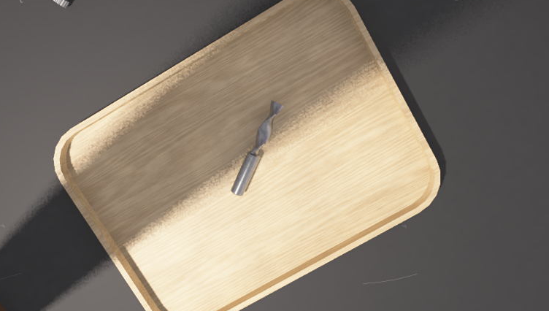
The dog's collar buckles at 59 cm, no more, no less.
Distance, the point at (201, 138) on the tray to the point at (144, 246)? Roughly 11.3 cm.
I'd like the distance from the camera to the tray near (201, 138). Estimated at 42.3 cm.
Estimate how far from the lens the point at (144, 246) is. The depth is 43.9 cm.
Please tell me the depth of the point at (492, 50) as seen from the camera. The point at (492, 50) sits about 41.7 cm away.
